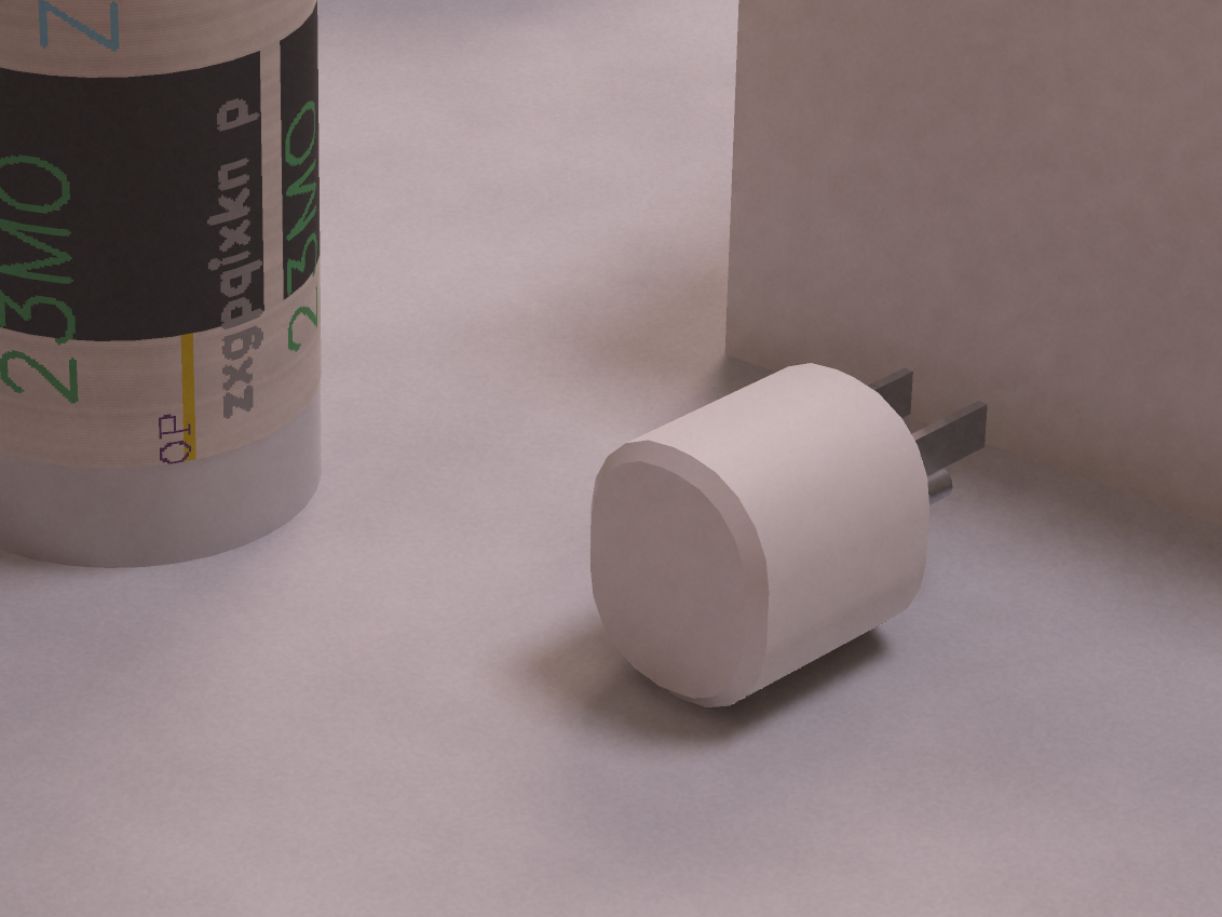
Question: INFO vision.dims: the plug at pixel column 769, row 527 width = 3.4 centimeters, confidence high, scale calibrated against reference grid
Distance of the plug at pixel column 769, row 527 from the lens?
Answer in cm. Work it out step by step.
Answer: True span = 3.4 cm (given)
Edges: (731, 395), (859, 634)
Span in the image = √((859 − 731)² + (634 − 395)²) = 271 px
Focal length ≈ 4410 px
Depth = focal length × true span ÷ span in the image = 4410 × 3.4 ÷ 271 = 55.3 cm
